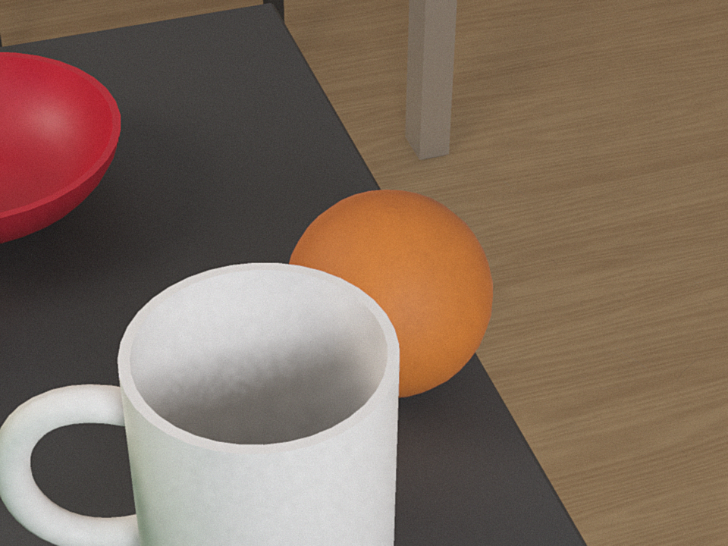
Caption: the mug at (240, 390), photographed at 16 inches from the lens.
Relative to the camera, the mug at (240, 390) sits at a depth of 16 inches.
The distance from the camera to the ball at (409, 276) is 16.6 inches.
